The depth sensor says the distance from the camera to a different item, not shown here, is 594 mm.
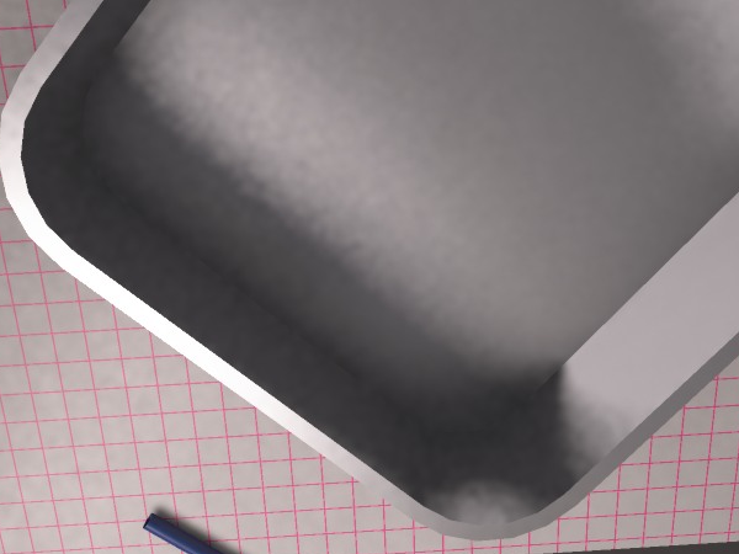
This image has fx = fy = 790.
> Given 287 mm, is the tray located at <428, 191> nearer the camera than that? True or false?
True.
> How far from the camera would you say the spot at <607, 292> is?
The spot at <607, 292> sits about 235 mm away.
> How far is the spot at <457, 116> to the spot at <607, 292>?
Somewhere around 69 mm.
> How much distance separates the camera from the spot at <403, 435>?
The depth is 231 mm.
